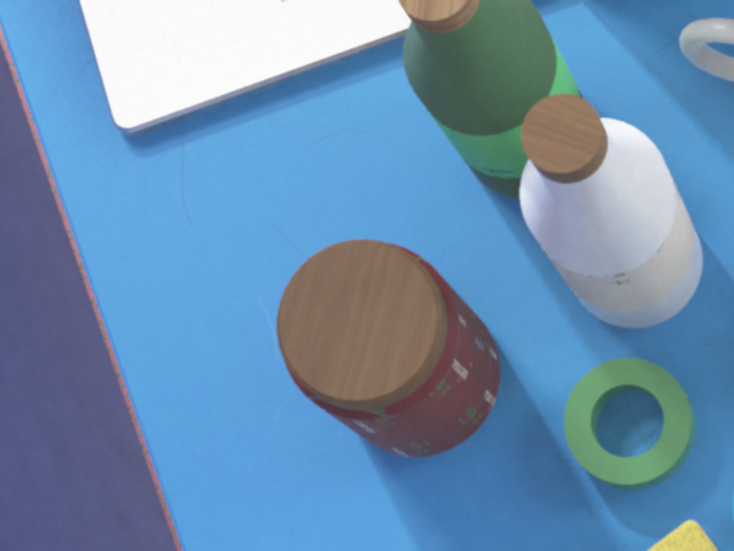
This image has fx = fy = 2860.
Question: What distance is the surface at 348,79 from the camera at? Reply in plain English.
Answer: Measured from the camera, the surface at 348,79 is 1315 mm away.

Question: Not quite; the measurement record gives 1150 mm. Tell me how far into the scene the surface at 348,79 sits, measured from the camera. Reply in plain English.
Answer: The depth of the surface at 348,79 is 1150 mm.

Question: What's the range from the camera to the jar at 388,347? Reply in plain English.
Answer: The jar at 388,347 is at a depth of 1003 mm.

